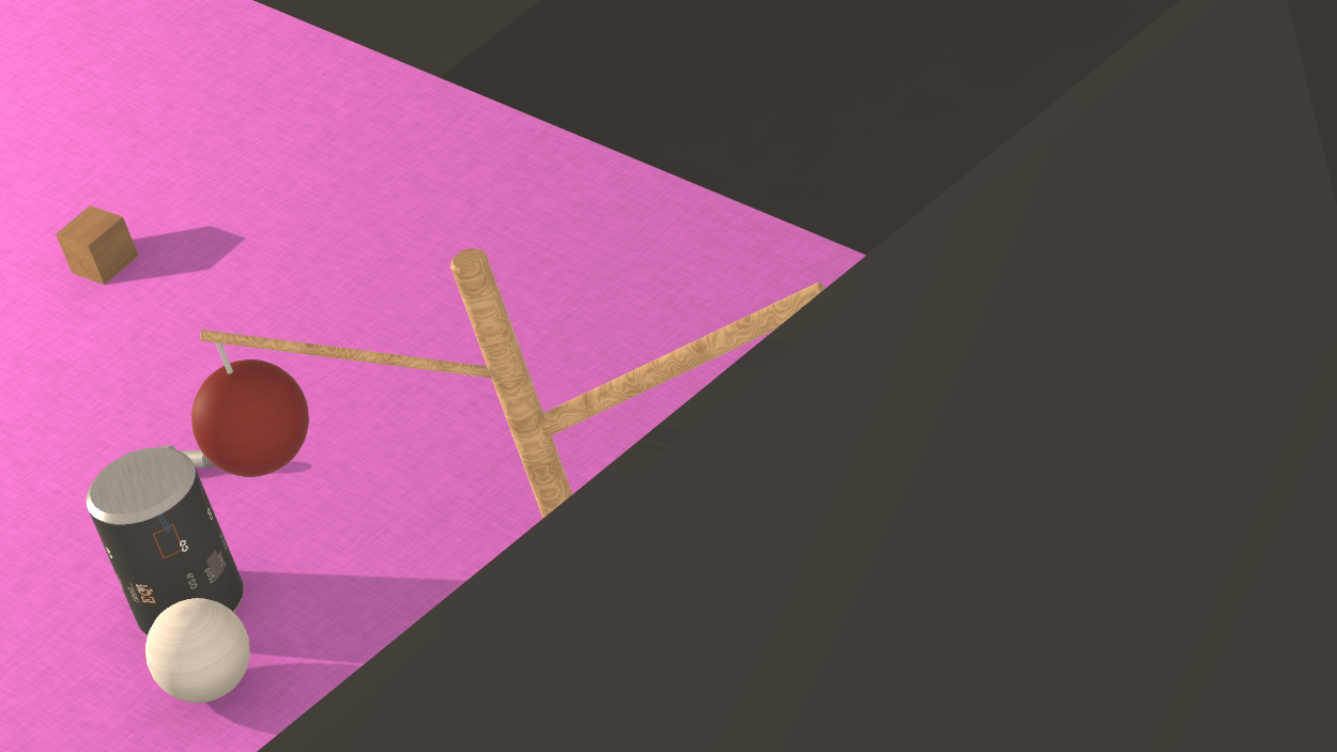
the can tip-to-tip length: 10 centimeters
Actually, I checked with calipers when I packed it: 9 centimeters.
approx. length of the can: 9 centimeters
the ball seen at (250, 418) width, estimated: 6 centimeters
